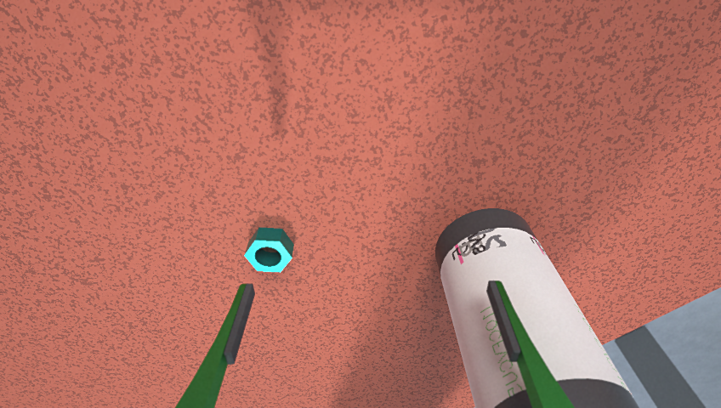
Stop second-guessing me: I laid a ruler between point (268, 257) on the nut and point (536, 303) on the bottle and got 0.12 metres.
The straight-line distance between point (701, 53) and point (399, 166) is 0.12 metres.
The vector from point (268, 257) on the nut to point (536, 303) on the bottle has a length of 0.12 metres.
